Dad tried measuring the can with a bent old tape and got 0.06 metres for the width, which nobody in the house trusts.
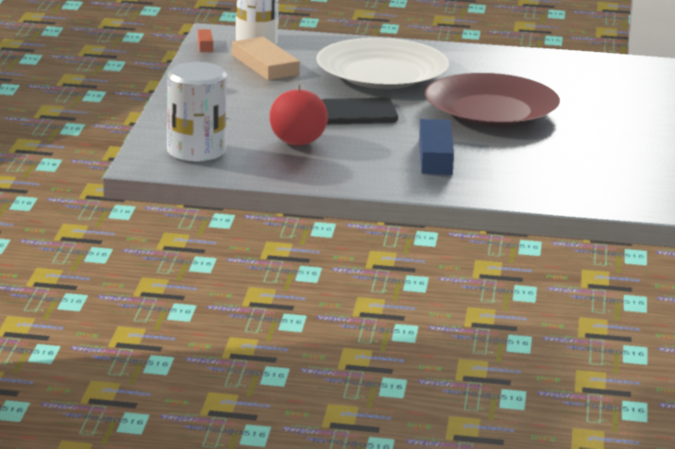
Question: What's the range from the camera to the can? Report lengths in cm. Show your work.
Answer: Physical size: about 7.3 cm
Endpoints: (167, 112), (226, 112)
Size in pixels = 226 - 167 = 59 px
Focal length: about 2160 px
Depth = focal length * physical size / size in pixels = 2160 * 7.3 / 59 = 267.3 cm
